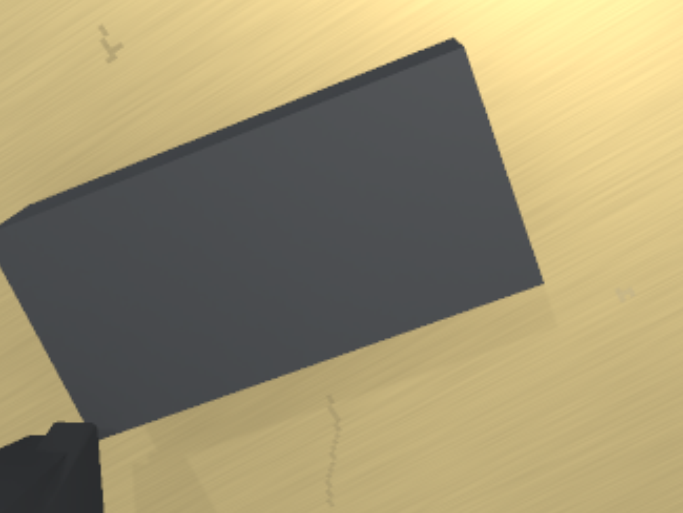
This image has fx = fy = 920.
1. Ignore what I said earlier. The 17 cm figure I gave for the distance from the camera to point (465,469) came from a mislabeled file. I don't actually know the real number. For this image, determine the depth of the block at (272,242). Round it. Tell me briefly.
Roughly 11 cm from the viewpoint.
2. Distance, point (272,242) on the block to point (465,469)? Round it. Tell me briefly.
Around 5 cm.
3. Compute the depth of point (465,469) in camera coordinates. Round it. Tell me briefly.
13 cm from the camera.
